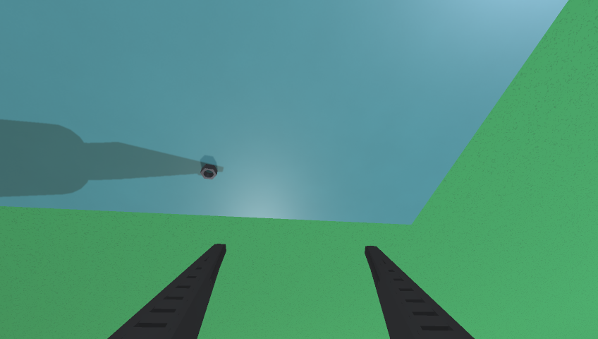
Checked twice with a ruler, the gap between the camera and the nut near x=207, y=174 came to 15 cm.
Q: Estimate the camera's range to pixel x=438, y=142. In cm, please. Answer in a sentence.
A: The camera is 15.5 centimetres from pixel x=438, y=142.
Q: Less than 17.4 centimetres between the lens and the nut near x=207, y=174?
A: yes
